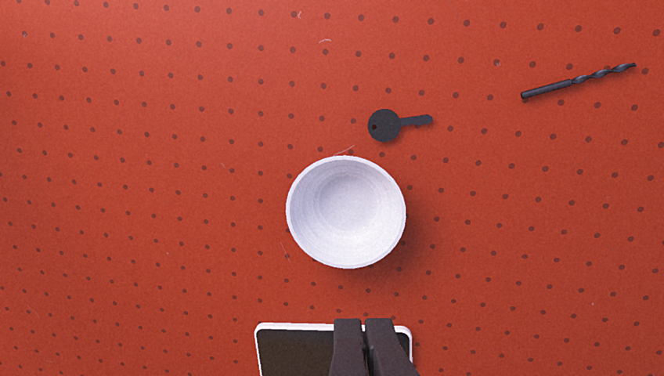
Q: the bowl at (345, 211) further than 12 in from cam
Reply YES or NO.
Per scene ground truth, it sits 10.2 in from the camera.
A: NO.
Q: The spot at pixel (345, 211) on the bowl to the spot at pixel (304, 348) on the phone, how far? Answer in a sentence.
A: Taking depth into account, the spot at pixel (345, 211) on the bowl and the spot at pixel (304, 348) on the phone are 4.4 in apart.
